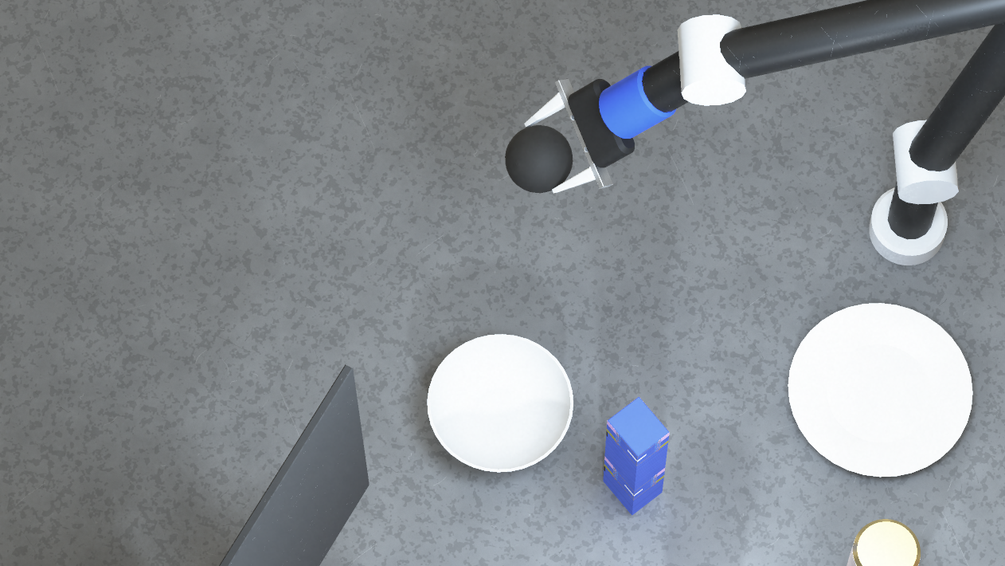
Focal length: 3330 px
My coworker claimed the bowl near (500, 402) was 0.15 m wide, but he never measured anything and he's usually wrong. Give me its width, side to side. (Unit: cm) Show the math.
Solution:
Depth ≈ 337.4 cm
Endpoints: (450, 453), (550, 353)
Size in pixels = √((550 − 450)² + (453 − 353)²) = 141 px
Physical size = depth × size in pixels / focal length = 337.4 × 141 / 3330 = 14.3 cm
